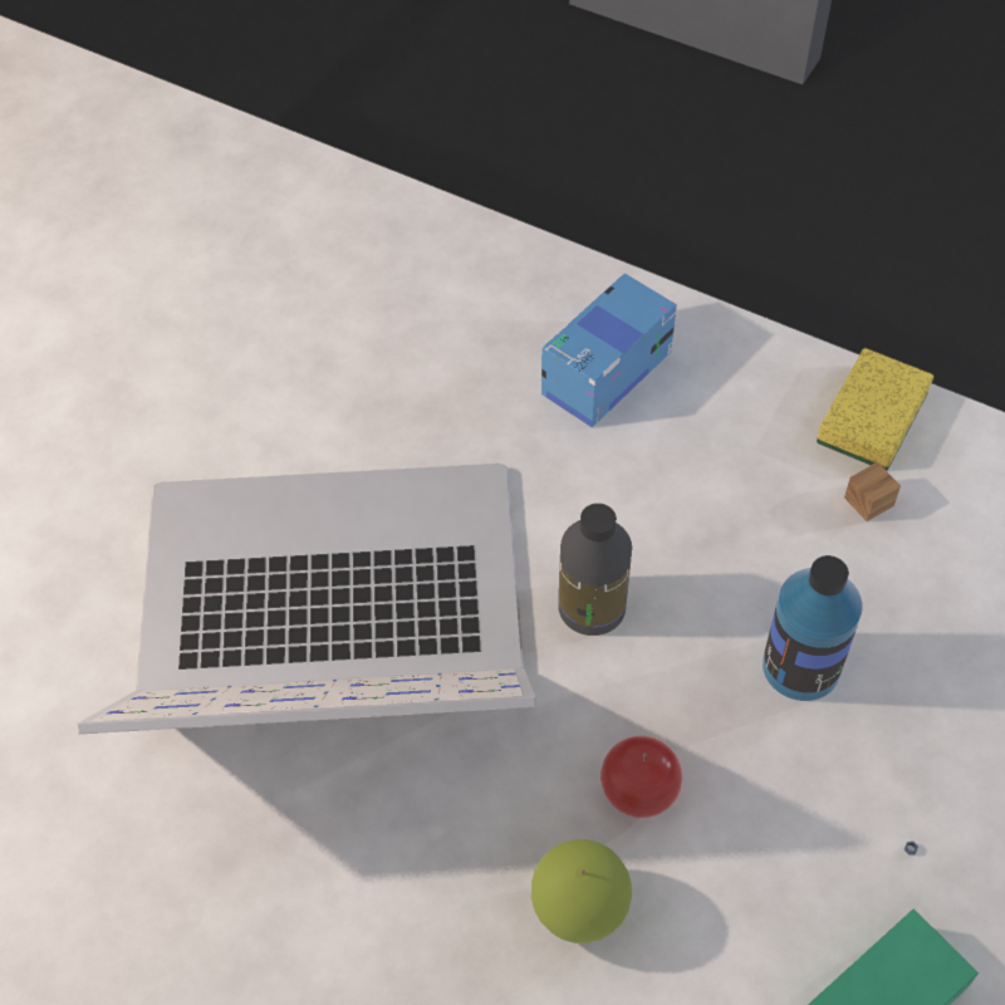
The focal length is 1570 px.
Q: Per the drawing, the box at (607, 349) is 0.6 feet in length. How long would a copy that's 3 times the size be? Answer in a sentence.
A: That would be 1.8 feet.
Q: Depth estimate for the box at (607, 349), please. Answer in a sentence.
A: It's 6.1 feet away.
